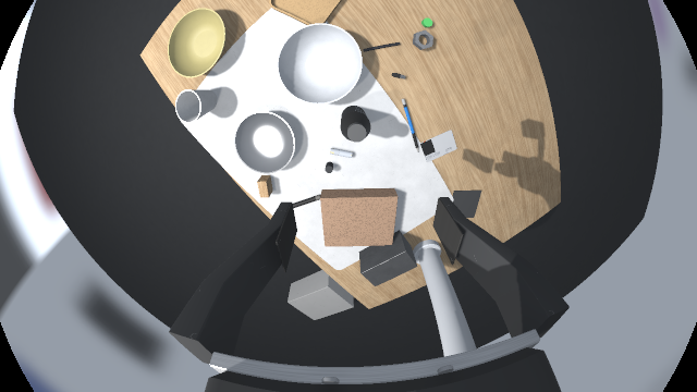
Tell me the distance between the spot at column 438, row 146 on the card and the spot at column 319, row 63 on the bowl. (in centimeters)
I get 32.9 centimeters.
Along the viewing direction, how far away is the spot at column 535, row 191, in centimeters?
It's about 58.5 centimeters away.
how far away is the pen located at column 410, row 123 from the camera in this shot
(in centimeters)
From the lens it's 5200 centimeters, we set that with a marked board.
Roughly 48.3 centimeters. The 5200 centimeters figure must have the wrong number or unit.
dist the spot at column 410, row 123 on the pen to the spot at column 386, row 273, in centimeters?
39.4 centimeters or so.
